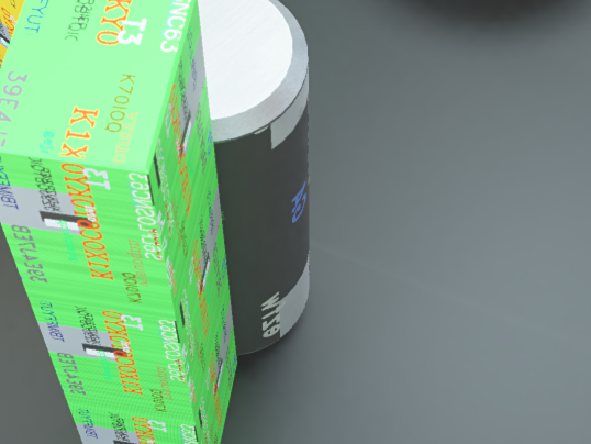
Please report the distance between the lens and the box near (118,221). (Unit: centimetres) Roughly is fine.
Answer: 30
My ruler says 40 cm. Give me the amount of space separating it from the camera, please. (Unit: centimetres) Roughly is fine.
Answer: 40
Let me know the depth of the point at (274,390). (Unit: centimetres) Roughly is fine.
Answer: 62
